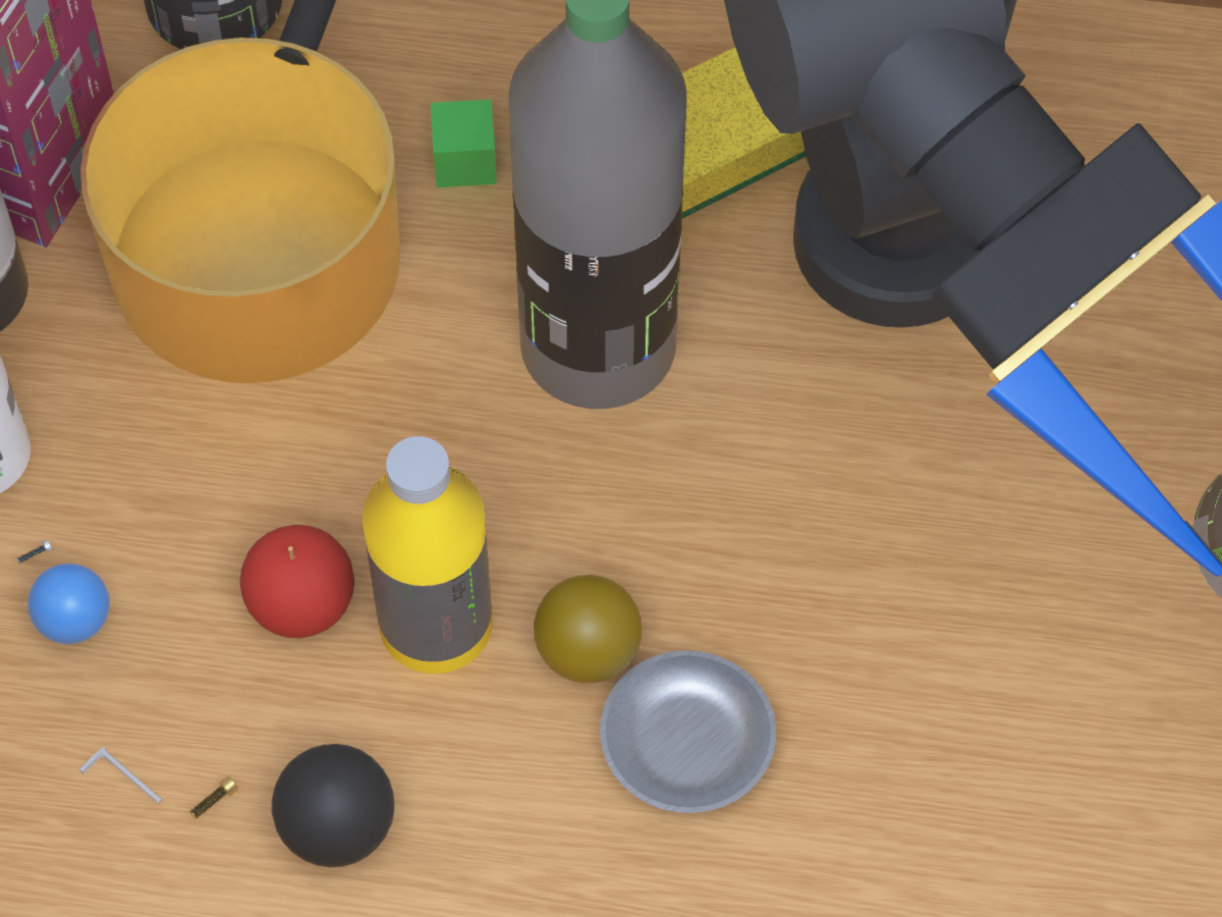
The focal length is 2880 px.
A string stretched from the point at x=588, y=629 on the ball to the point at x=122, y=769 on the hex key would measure 0.25 m.
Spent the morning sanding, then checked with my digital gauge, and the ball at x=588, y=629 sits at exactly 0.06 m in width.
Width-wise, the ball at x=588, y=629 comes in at 0.06 m.
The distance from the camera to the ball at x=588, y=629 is 1.6 m.
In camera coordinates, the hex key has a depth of 1.62 m.
